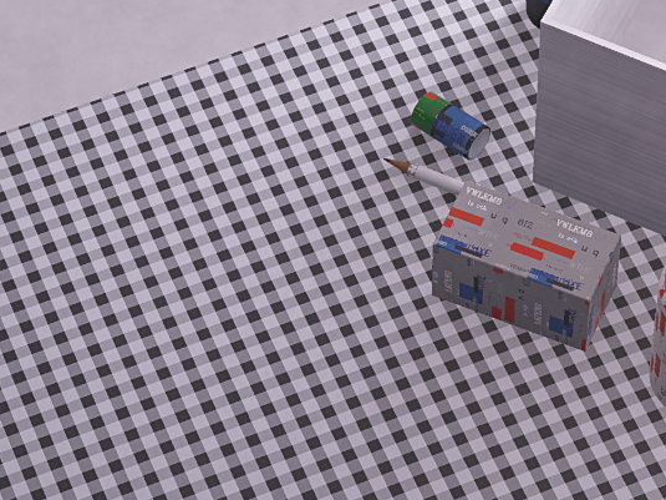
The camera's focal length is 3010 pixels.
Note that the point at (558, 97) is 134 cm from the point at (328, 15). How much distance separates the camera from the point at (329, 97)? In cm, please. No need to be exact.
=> 240
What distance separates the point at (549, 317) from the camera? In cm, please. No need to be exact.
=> 225
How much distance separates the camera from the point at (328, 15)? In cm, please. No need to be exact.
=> 356
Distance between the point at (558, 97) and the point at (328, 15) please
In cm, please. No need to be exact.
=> 134
